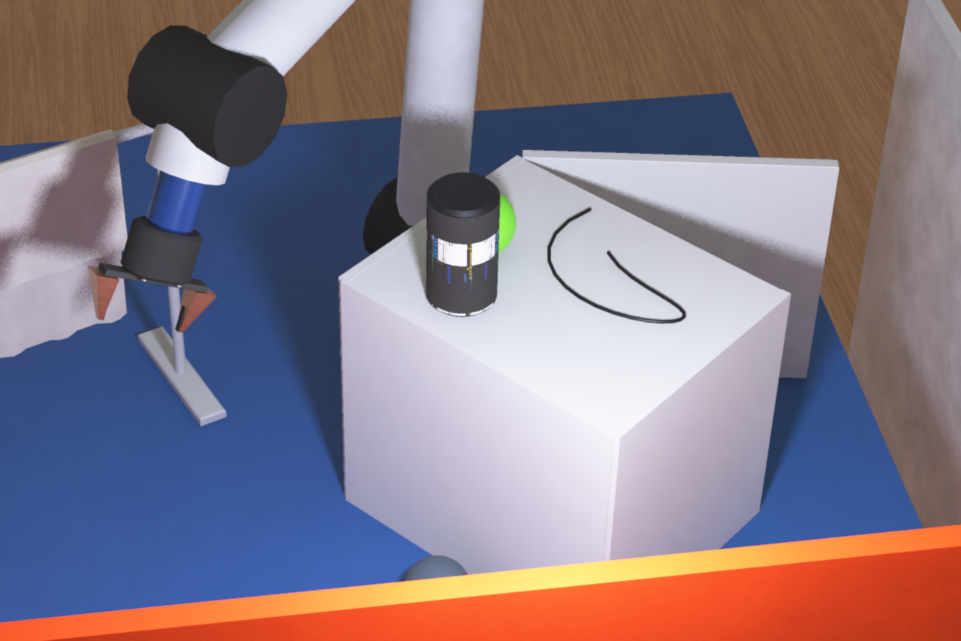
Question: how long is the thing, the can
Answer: approx. 0.13 meters

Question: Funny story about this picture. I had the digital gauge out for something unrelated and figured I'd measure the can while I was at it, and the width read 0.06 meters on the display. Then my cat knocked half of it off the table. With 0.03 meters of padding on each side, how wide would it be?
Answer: 0.12 meters

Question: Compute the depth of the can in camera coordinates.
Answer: approx. 1.8 meters

